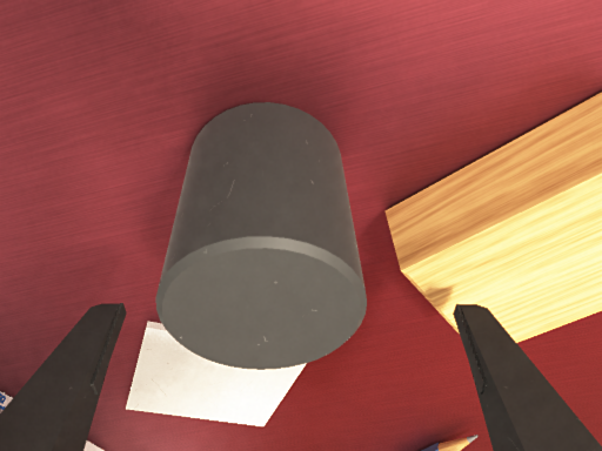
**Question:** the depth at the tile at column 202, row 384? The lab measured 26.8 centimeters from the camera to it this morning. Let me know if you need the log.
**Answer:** 26.8 centimeters

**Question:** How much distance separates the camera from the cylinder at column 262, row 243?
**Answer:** 10.7 centimeters

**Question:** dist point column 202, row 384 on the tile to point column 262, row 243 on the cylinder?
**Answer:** 18.9 centimeters

